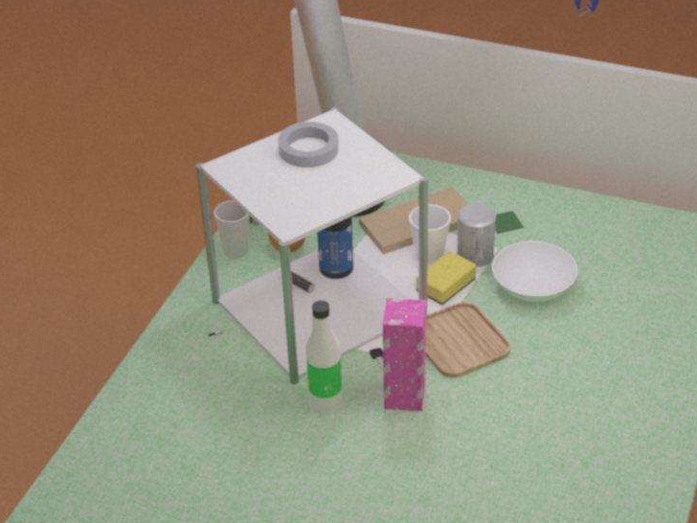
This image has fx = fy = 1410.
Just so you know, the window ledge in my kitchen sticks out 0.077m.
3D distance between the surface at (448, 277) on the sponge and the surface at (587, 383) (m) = 0.4
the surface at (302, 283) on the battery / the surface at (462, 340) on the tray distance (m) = 0.3
